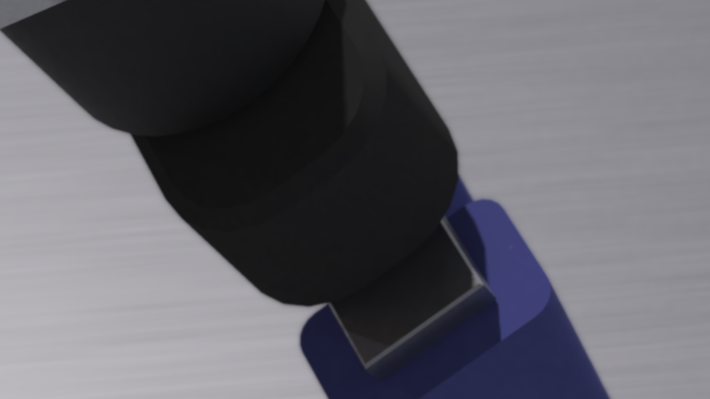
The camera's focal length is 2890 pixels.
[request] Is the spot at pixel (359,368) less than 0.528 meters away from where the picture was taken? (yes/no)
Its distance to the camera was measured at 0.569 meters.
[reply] no
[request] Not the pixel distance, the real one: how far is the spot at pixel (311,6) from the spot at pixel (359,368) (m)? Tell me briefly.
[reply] Straight line: 0.075 meters.
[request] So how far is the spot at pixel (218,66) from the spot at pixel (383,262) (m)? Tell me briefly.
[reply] It comes to 0.055 meters.
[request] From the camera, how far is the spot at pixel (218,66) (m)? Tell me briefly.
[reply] It's 0.534 meters away.
